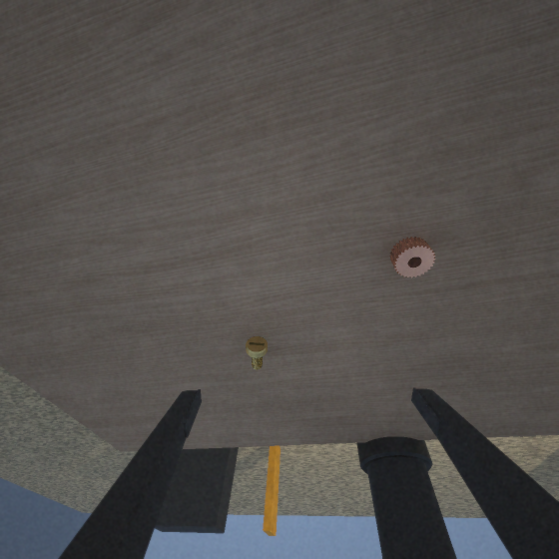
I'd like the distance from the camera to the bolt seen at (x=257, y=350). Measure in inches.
about 8.8 inches

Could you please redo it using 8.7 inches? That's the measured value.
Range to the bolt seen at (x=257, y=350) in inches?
8.7 inches

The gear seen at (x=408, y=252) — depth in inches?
about 6.4 inches

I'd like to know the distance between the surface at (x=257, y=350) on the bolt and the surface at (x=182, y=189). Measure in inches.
about 5.3 inches

